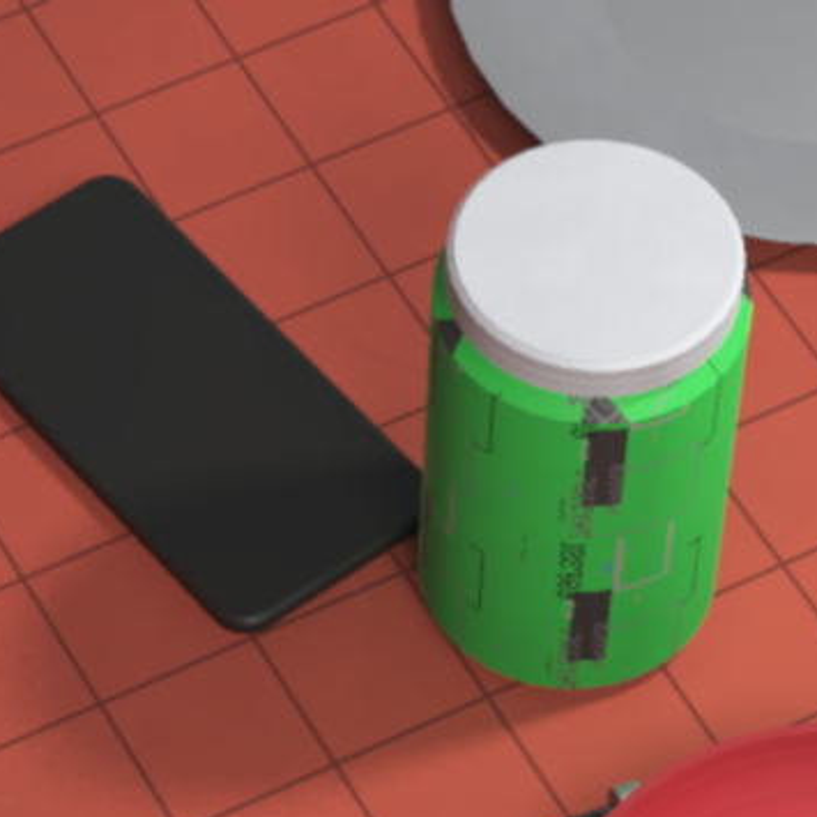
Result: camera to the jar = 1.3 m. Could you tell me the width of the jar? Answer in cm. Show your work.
Distance from the camera = 130.0 cm (your figure)
Opposite edges: (427, 406), (735, 421)
Size in the image = √((735 − 427)² + (421 − 406)²) = 308 px
Focal length ≈ 4870 px
Actual size = distance from the camera × size in the image / focal length = 130.0 × 308 / 4870 = 8.2 cm
